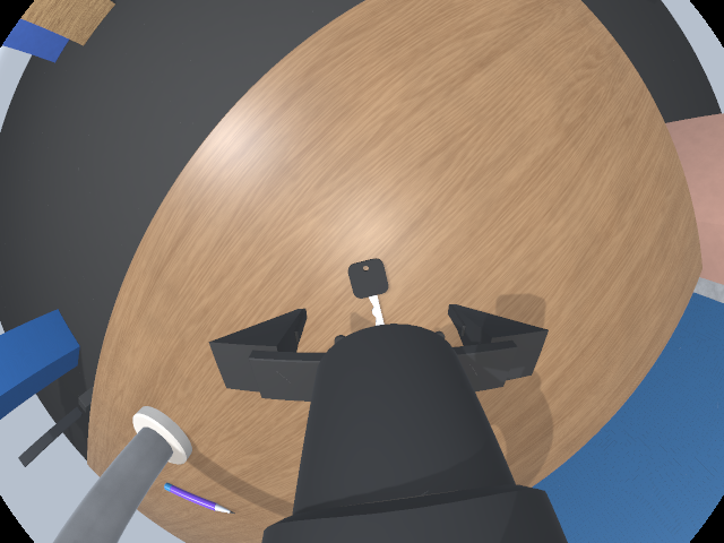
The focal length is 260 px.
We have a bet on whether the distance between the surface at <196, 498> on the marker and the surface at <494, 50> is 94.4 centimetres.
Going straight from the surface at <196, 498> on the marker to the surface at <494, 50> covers 69.1 centimetres.
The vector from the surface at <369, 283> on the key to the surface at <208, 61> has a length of 116.8 centimetres.
